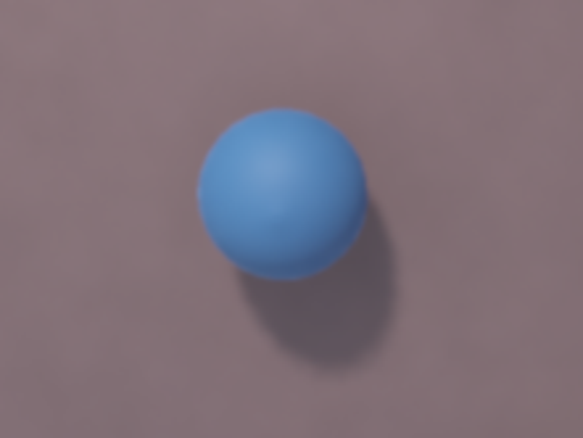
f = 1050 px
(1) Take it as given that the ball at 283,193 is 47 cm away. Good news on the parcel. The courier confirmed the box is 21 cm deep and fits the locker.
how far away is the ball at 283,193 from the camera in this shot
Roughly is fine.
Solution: The depth is 47 cm.
